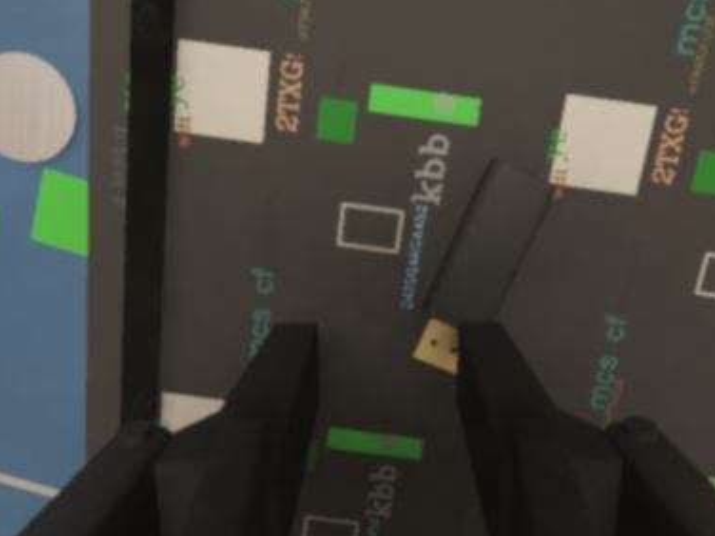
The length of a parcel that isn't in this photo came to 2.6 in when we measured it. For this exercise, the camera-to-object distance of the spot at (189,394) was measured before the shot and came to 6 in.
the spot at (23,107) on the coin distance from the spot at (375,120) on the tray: 3 in
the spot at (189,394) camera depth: 6 in
